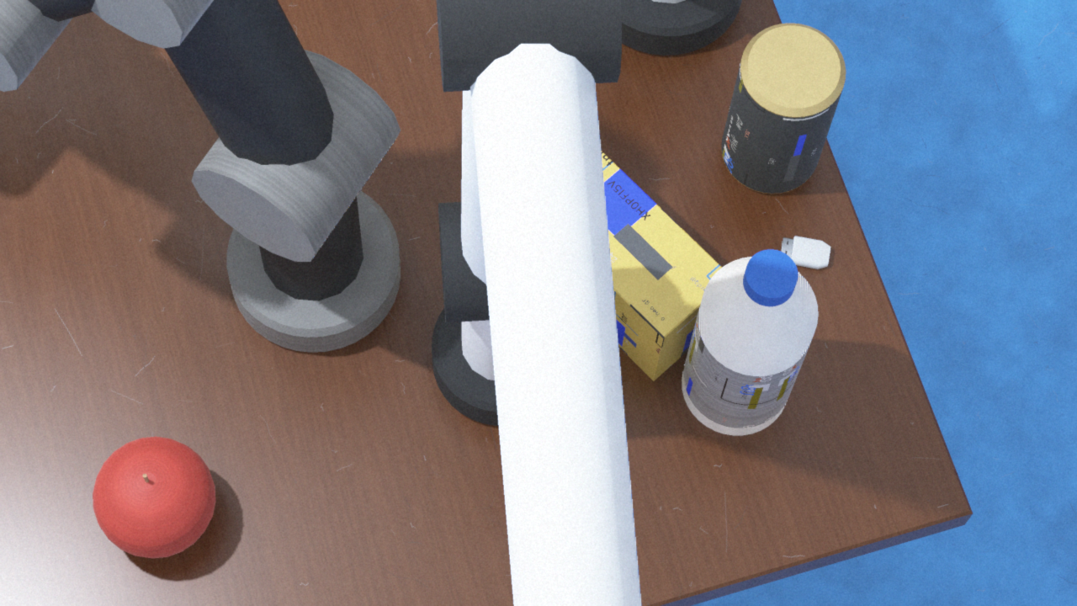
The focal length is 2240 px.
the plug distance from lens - 148 cm
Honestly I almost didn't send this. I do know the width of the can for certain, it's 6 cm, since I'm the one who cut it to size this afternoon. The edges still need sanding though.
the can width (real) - 6 cm
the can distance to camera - 129 cm
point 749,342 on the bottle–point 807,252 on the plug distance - 17 cm
